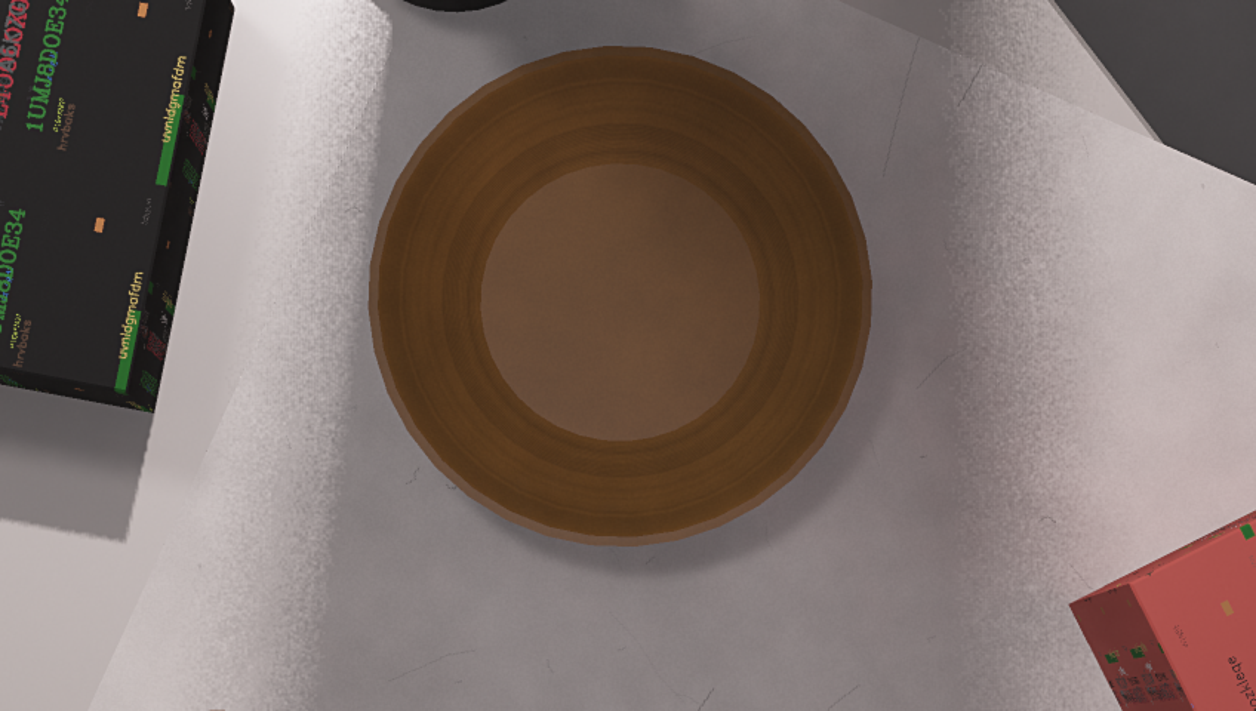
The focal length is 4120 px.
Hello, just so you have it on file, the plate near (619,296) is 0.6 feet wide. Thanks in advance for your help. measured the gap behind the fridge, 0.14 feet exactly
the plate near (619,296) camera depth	5 feet.
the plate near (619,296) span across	0.6 feet.
